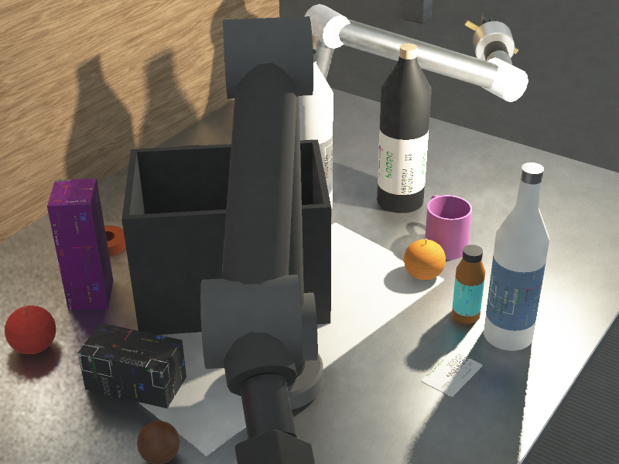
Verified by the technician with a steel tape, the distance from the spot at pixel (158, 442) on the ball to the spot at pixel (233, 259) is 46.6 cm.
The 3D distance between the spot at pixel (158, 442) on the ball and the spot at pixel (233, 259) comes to 46.6 cm.
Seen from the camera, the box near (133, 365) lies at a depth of 172.7 cm.
